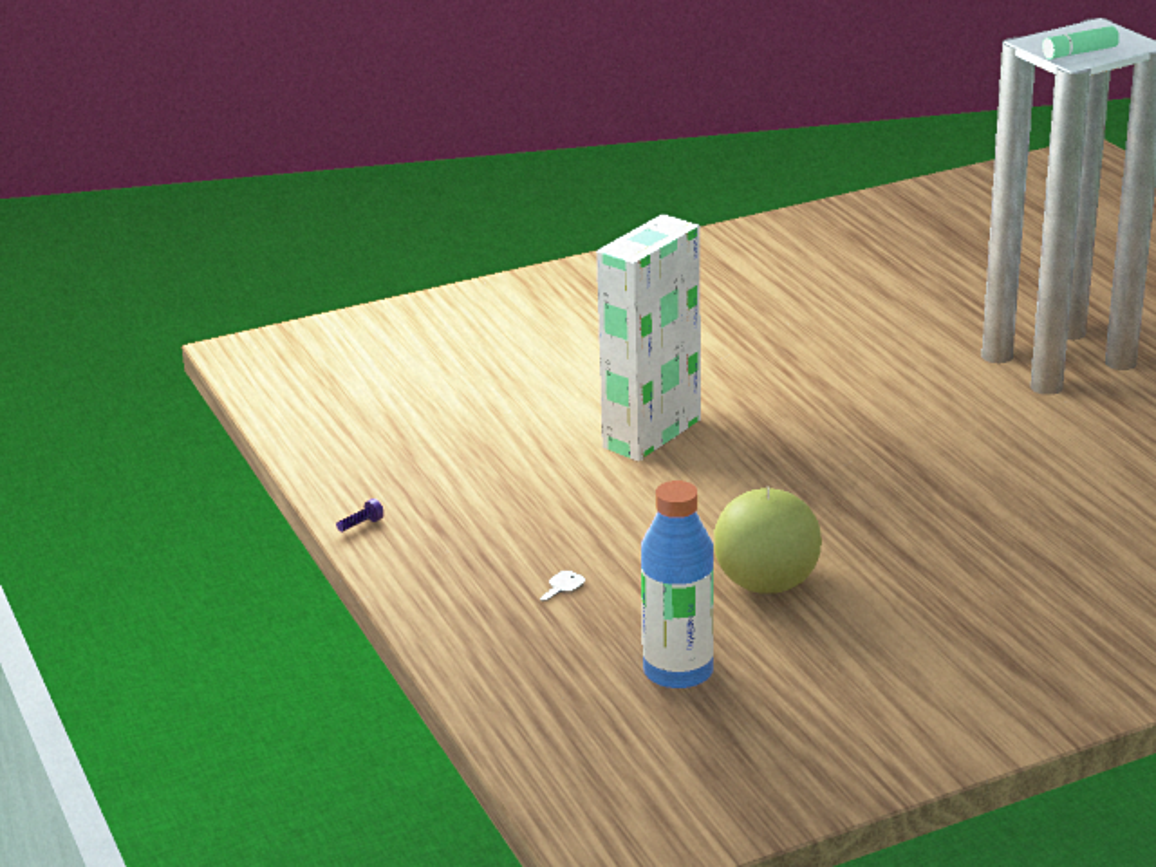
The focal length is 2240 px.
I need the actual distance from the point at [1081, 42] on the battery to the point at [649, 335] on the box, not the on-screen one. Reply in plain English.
About 0.44 metres apart.
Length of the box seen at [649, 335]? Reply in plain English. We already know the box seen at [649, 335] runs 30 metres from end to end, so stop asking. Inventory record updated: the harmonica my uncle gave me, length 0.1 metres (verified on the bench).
Roughly 0.2 metres. The 30 metres figure must have the wrong number or unit.
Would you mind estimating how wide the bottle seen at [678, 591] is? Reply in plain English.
I'd say 0.05 metres.
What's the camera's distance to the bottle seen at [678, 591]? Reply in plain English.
Approximately 1.61 metres.
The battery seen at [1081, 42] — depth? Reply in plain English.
I'd estimate 1.89 metres.
